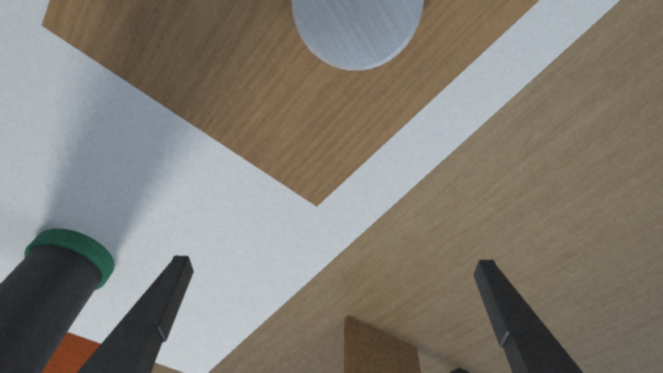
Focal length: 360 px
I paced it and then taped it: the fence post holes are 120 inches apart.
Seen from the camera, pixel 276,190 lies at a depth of 14 inches.
